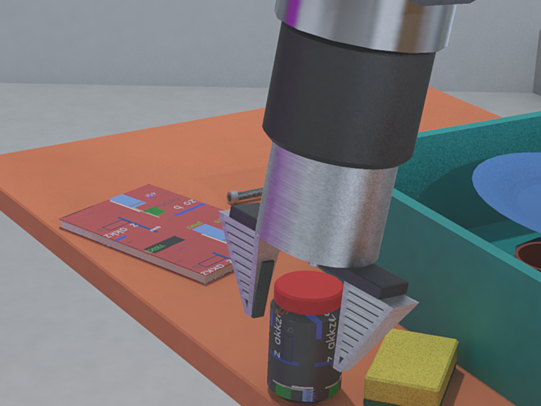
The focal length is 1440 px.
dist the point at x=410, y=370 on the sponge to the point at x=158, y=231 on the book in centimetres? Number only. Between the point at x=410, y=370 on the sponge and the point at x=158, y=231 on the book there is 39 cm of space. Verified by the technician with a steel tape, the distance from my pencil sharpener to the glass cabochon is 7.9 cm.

39

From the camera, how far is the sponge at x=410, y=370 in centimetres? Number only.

121.3

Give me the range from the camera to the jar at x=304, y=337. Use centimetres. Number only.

117.9

